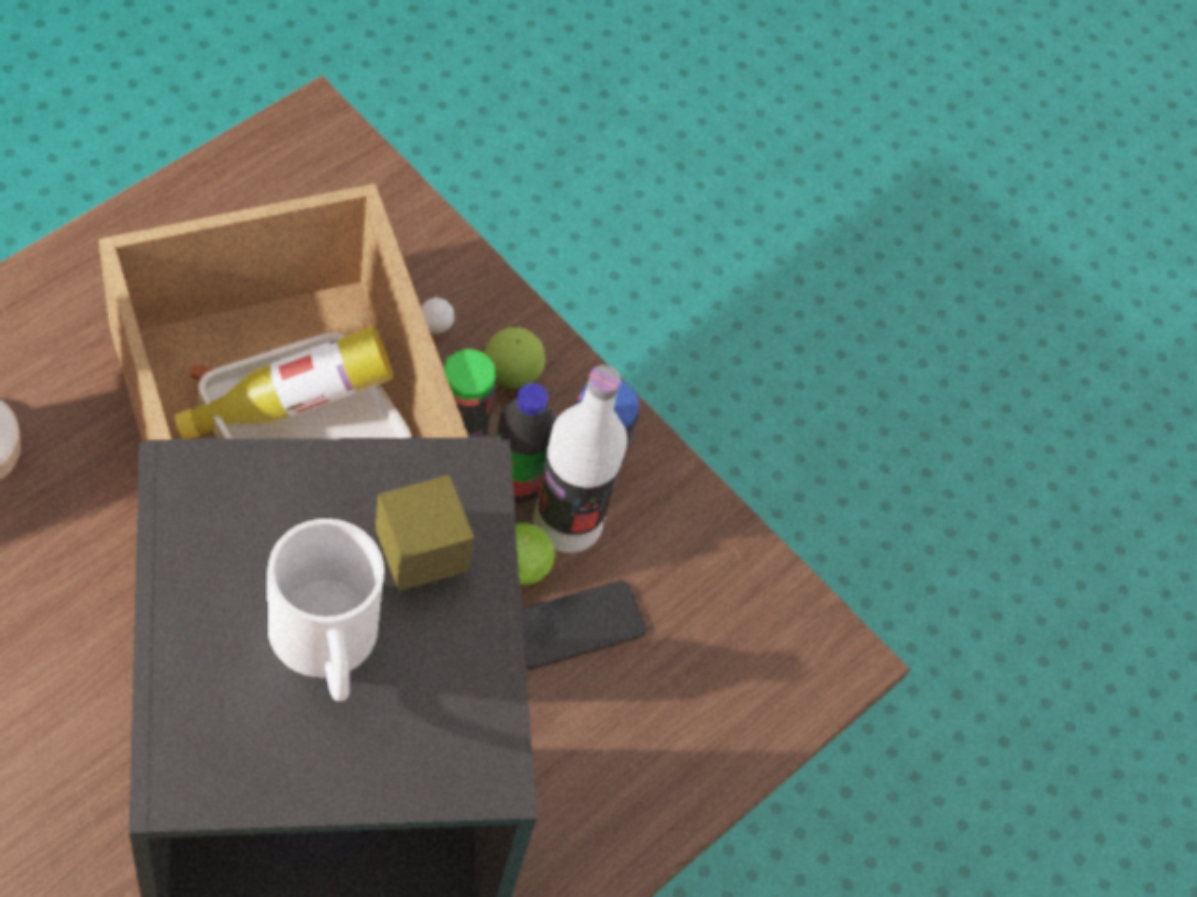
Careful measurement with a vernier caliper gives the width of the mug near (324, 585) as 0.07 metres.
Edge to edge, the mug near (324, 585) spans 0.07 metres.
